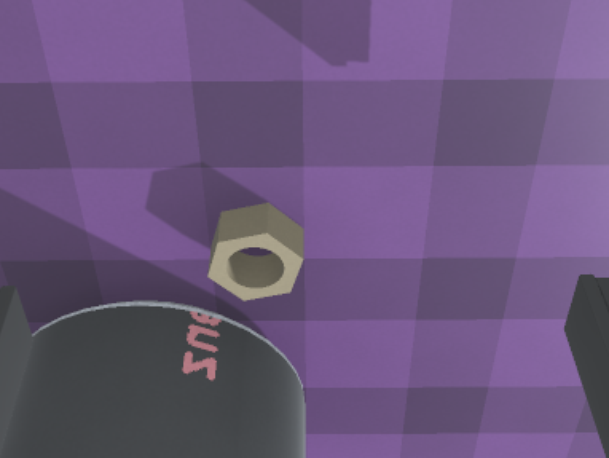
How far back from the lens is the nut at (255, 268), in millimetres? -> 163 millimetres
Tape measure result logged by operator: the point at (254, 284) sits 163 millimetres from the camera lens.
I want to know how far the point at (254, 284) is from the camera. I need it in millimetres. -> 163 millimetres
